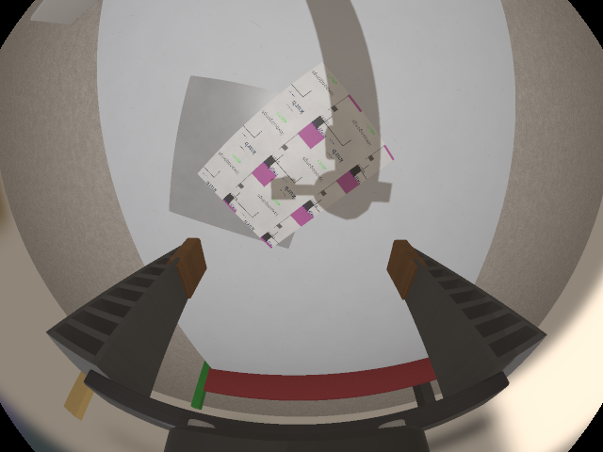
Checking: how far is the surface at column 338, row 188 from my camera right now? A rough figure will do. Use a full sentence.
Measured from the camera, the surface at column 338, row 188 is 15 inches away.

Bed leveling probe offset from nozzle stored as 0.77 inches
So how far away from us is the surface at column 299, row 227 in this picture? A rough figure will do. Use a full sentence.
The depth of the surface at column 299, row 227 is 17 inches.

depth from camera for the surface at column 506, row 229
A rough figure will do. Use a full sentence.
The camera depth at the surface at column 506, row 229 is 44 inches.

